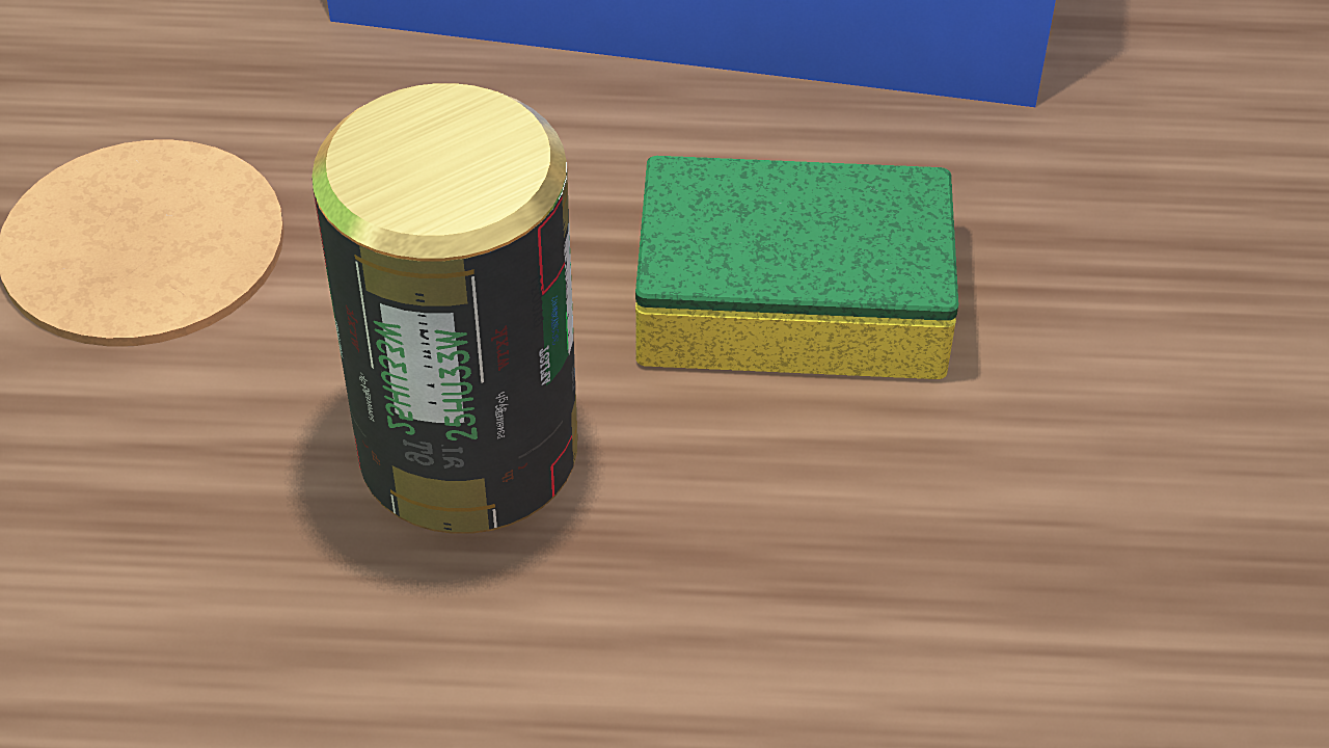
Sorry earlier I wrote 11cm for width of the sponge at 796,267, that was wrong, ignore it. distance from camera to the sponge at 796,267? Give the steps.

Physical size ≈ 9.7 cm
Opposite edges: (639, 259), (956, 274)
Size in pixels = √((956 - 639)² + (274 - 259)²) = 317 px
Focal length ≈ 2040 px
Depth = focal length × physical size / size in pixels = 2040 × 9.7 / 317 = 62.4 cm
